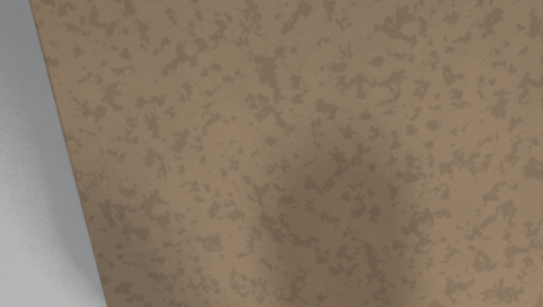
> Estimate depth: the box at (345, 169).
19.6 cm
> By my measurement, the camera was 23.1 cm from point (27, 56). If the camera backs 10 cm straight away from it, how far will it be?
33.1 cm
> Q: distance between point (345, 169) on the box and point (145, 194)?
5 cm
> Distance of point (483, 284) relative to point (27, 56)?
14.1 cm
